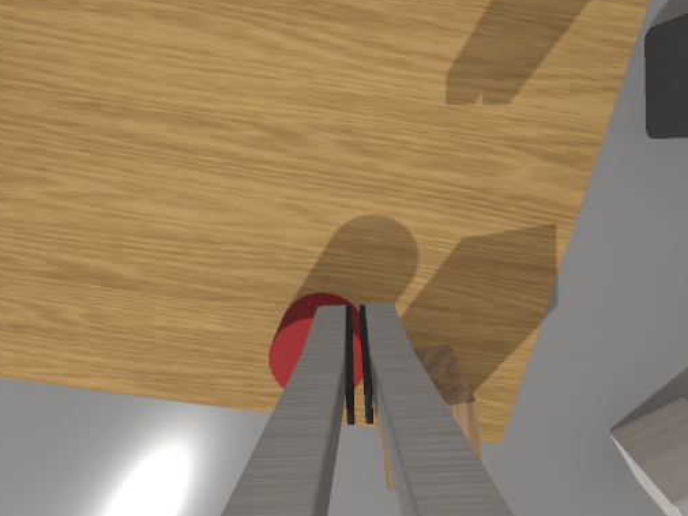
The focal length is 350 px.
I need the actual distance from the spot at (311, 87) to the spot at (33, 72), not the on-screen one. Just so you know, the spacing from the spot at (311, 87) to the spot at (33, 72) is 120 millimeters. 120 millimeters
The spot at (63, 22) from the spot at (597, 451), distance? 343 millimeters
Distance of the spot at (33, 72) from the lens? 148 millimeters
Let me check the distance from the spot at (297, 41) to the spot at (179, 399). 195 millimeters
